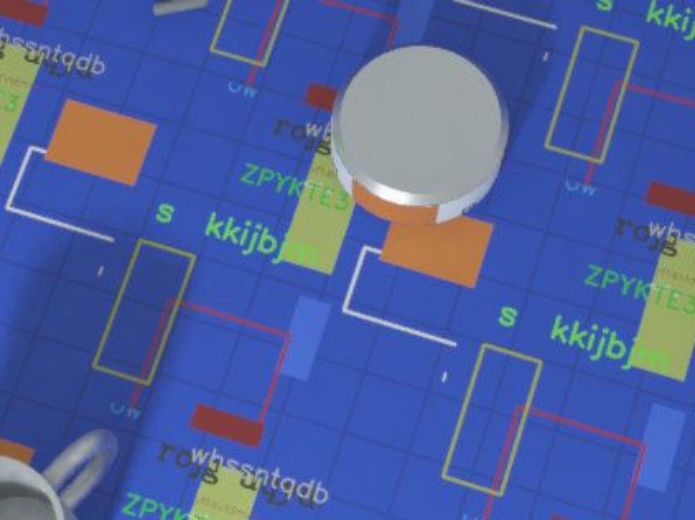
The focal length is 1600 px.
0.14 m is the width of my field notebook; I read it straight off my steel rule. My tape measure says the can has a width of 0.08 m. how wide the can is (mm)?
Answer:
80 millimetres.
